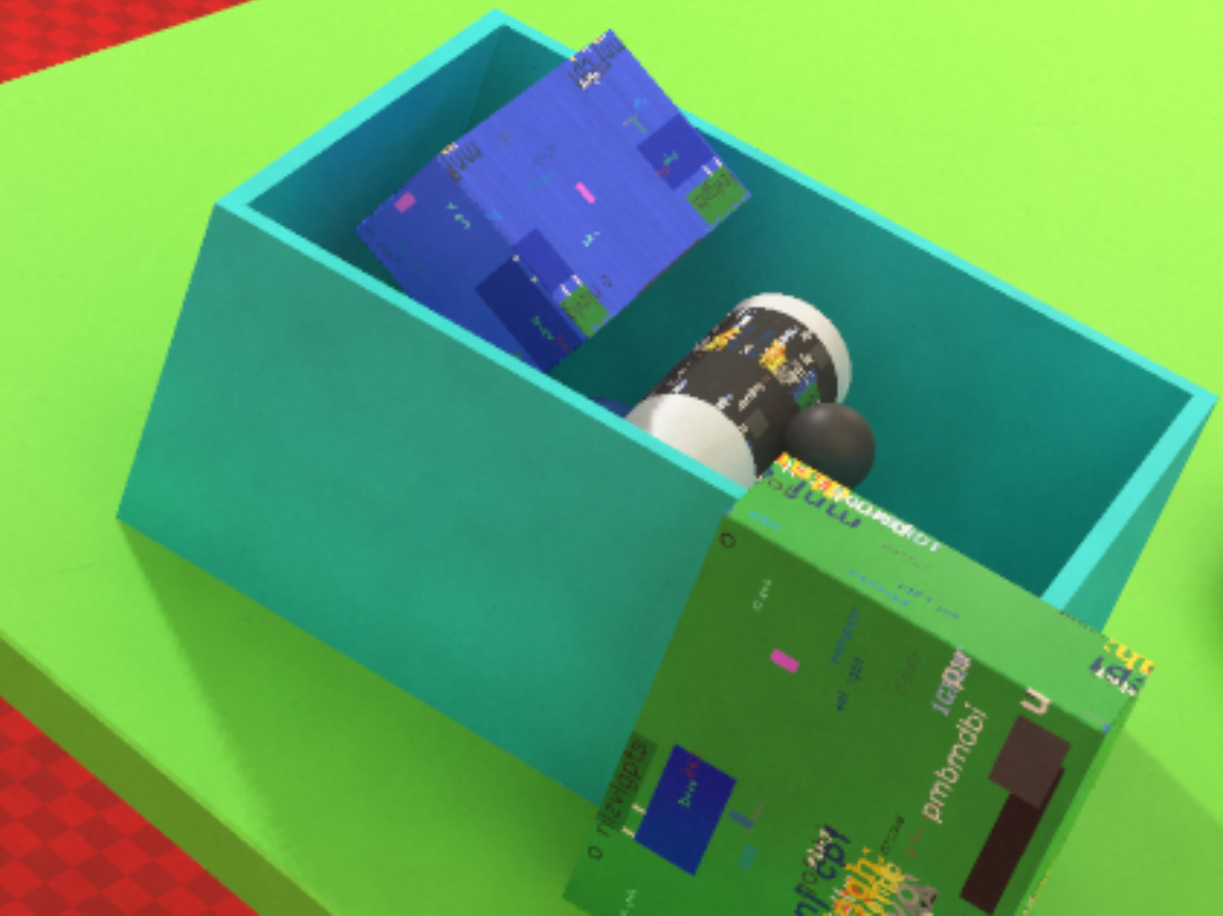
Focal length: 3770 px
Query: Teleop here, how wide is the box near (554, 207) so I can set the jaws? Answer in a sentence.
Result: I'd put it at 10 centimetres.
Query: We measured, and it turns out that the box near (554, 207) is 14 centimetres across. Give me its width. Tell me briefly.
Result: Based on your figure, 14 centimetres.
